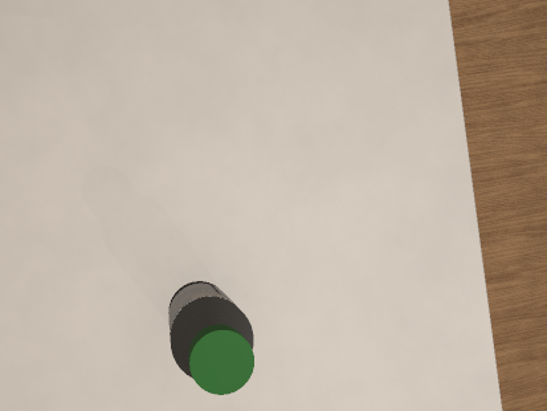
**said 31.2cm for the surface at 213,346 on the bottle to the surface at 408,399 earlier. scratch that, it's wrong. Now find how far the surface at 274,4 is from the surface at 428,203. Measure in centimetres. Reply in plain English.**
~19.4 centimeters

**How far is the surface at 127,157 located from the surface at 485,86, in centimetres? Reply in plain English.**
About 133.9 centimeters, straight-line.

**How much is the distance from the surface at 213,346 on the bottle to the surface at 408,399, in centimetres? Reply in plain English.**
It comes to 23.3 centimeters.

